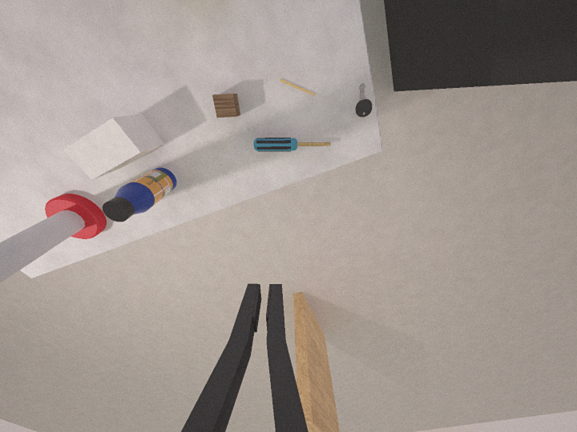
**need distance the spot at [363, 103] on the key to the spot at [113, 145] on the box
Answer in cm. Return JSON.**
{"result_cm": 35.3}

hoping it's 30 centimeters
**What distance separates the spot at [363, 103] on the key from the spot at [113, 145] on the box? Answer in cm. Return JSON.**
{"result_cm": 35.3}

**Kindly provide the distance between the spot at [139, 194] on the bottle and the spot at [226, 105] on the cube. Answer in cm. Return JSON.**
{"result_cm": 17}

